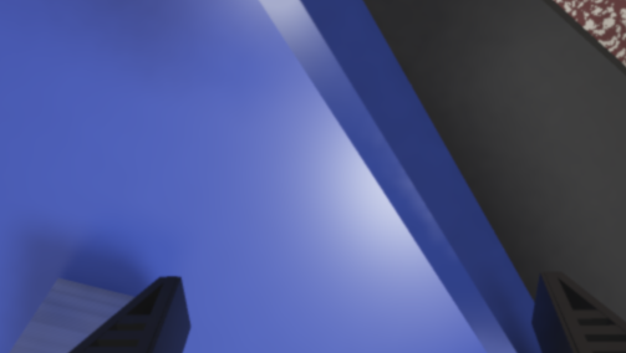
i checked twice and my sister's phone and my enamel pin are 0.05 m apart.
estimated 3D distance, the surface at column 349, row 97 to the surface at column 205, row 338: 0.155 m
